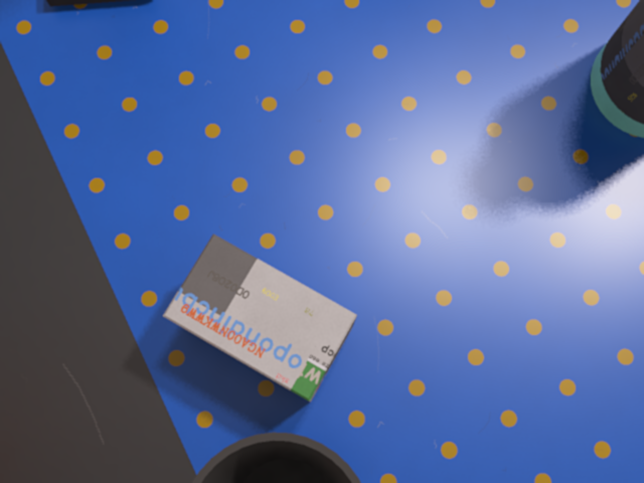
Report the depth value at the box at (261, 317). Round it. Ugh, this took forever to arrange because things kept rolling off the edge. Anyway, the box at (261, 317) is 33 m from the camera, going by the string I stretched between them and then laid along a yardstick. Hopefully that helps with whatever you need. 33 m can't be right. It looks like about 33 cm.
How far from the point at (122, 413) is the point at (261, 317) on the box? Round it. Straight line: 10 cm.
